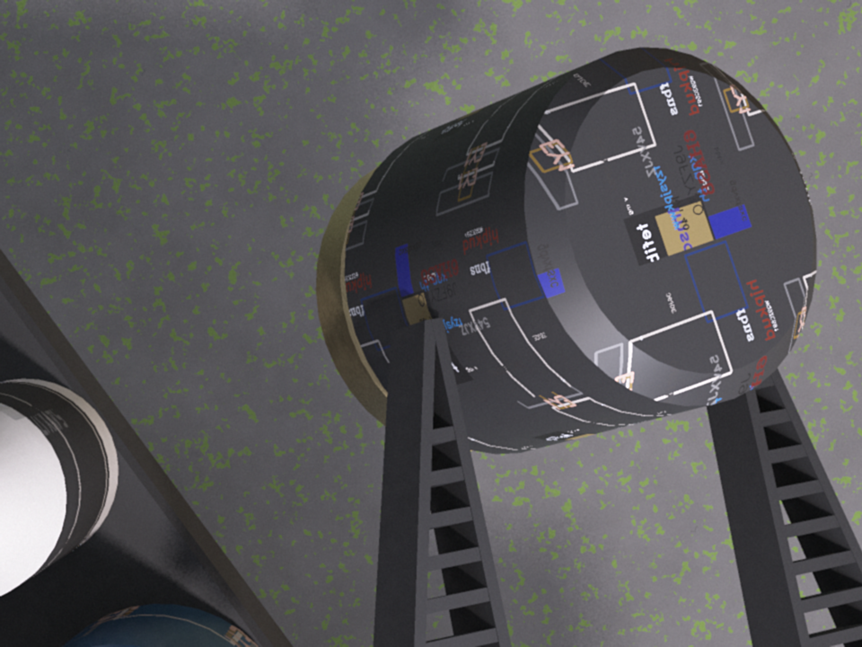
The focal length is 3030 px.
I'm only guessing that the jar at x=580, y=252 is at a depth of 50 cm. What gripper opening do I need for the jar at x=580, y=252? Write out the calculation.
Distance from the camera ~ 65.3 cm
Opposite edges: (520, 91), (609, 429)
Apparent size = sqrt((609 - 520)**2 + (429 - 91)**2) = 350 px
Real size = distance from the camera * apparent size / focal length = 65.3 * 350 / 3030 = 7.5 cm
